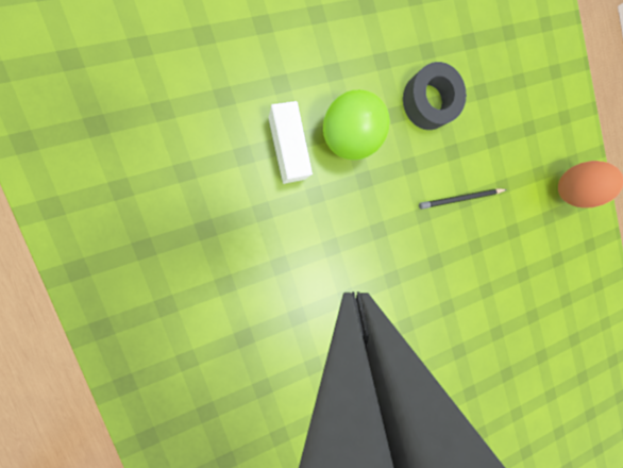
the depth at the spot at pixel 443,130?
30.7 cm

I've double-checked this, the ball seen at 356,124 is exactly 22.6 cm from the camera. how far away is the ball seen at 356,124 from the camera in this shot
22.6 cm

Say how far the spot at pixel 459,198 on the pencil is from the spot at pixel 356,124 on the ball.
15.3 cm

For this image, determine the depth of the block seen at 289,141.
23.8 cm

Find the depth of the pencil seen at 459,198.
30.6 cm

